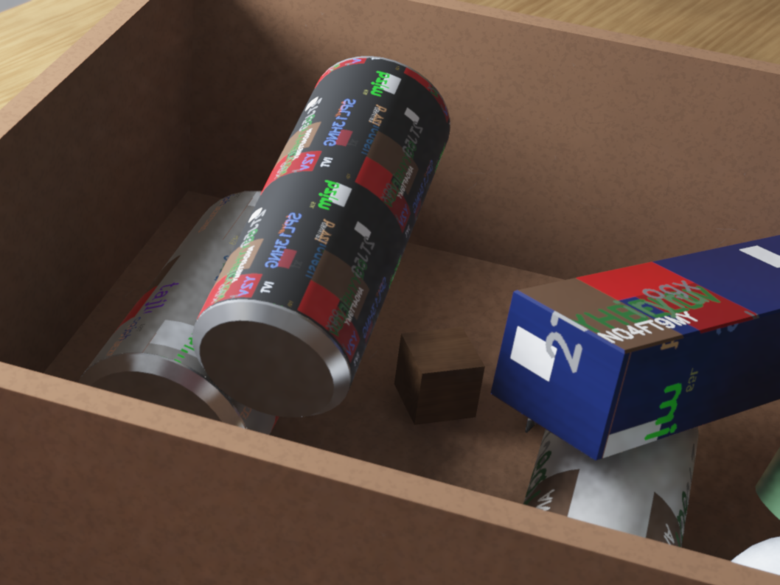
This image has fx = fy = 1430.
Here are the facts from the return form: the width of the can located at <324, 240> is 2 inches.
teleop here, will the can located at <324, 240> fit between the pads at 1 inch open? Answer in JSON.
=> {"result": false}
